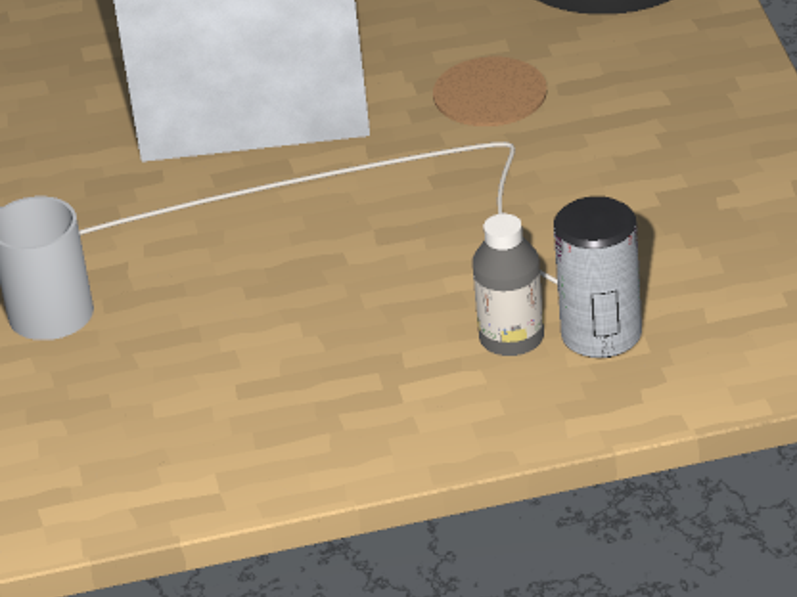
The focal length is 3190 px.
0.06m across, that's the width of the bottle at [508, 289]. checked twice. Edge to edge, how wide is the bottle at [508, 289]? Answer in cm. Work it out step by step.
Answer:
Physical span ≈ 6.0 cm (given)
Answer: 6.0 cm
